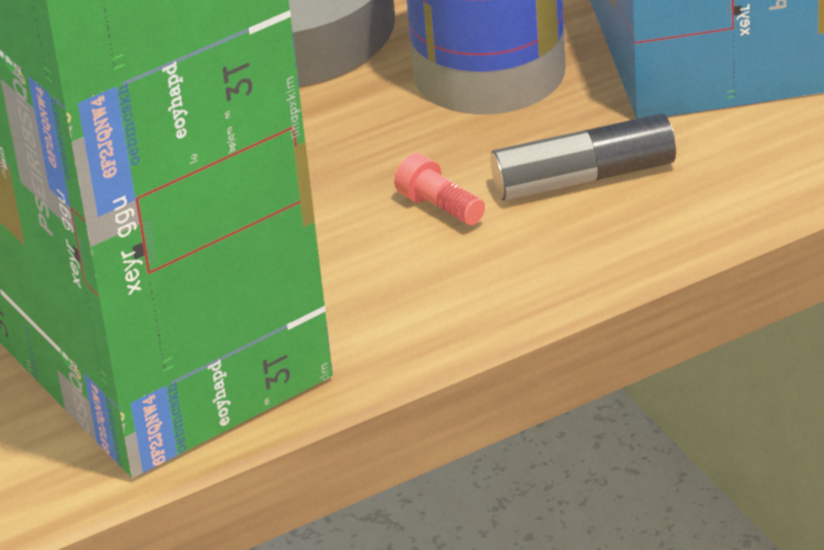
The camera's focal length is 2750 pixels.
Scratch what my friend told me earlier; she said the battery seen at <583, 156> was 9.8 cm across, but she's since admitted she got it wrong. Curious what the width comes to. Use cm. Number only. 1.4
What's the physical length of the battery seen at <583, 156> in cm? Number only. 5.2
